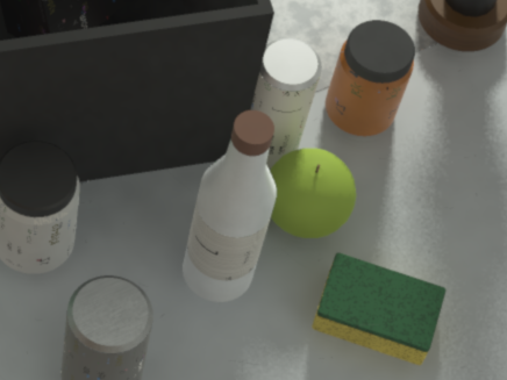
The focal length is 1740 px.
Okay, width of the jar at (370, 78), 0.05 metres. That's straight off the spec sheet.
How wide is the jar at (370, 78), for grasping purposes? 0.05 metres
